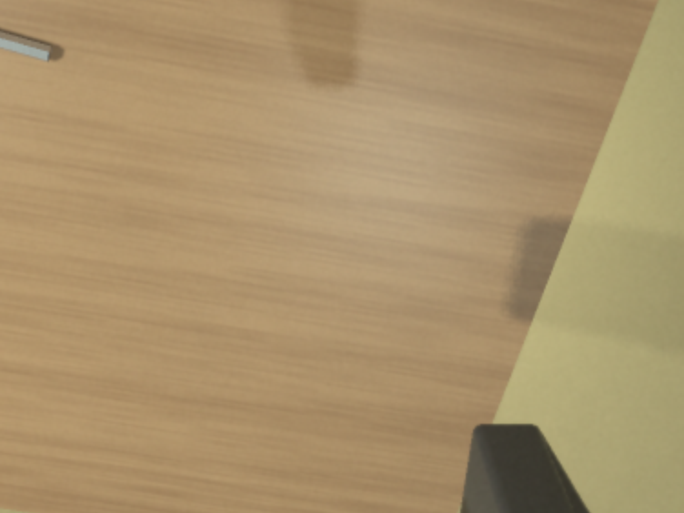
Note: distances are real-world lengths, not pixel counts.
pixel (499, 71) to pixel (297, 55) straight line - 55 millimetres.
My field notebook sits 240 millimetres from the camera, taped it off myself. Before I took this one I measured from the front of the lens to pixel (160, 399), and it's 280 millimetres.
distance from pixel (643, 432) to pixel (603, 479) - 23 millimetres.
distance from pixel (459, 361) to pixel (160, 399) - 98 millimetres.
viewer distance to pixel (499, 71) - 241 millimetres.
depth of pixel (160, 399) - 280 millimetres.
